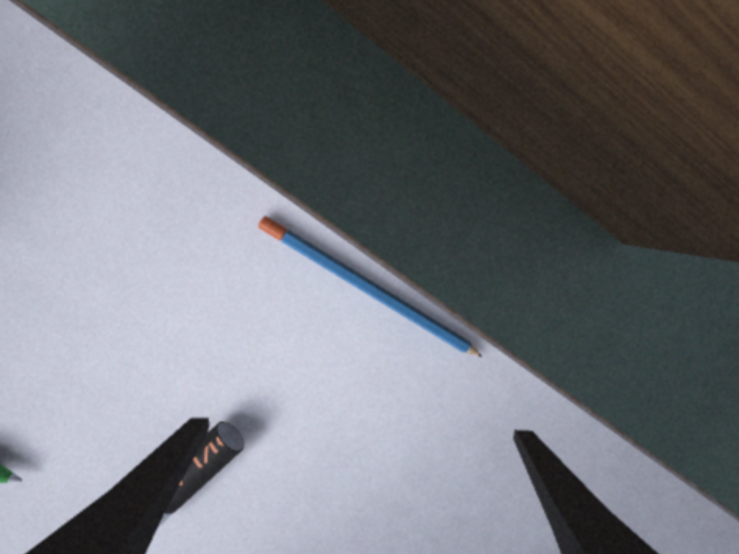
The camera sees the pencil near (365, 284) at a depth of 243 millimeters.
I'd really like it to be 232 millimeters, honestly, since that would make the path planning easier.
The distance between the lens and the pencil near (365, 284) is 243 millimeters.
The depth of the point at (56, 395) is 250 millimeters.
